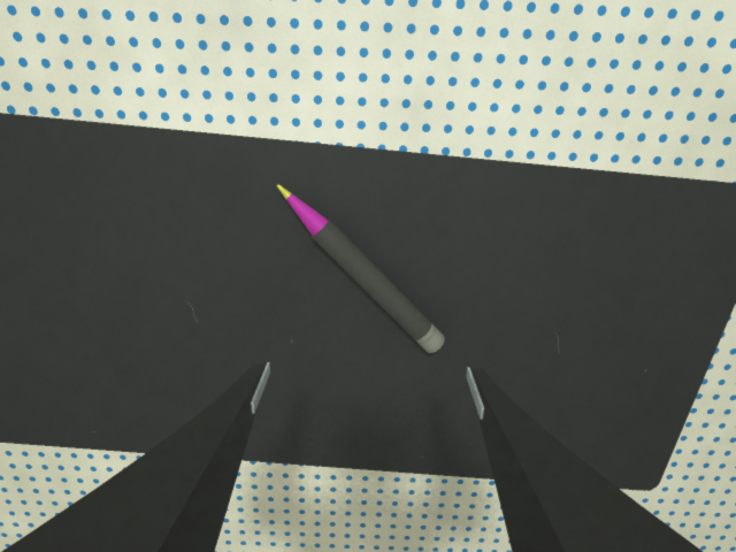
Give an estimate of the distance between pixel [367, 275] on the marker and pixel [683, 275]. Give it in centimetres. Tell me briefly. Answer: As the crow flies, pixel [367, 275] on the marker to pixel [683, 275] is 18.8cm.
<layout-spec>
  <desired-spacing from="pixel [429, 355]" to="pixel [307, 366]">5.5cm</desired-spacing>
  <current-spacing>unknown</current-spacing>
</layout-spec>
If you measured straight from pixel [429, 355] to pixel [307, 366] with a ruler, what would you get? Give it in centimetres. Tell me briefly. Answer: Going straight from pixel [429, 355] to pixel [307, 366] covers 7.9cm.
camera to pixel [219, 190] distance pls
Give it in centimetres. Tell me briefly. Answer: In camera coordinates, pixel [219, 190] has a depth of 24.4cm.
